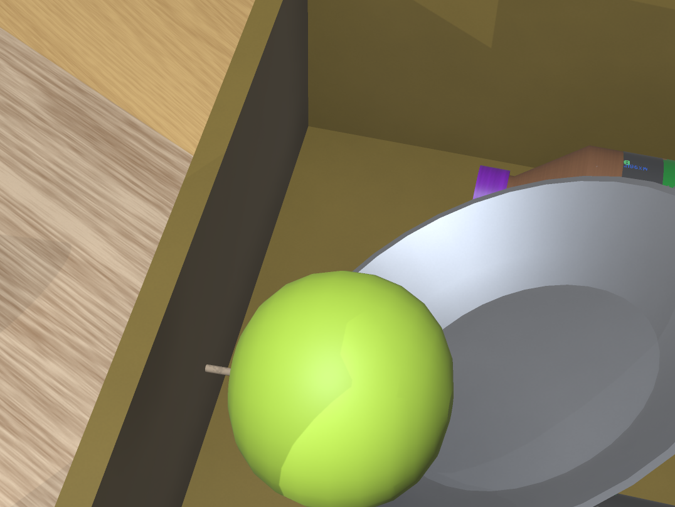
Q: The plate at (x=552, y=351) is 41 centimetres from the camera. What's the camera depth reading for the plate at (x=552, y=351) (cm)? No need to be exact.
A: 41 centimetres
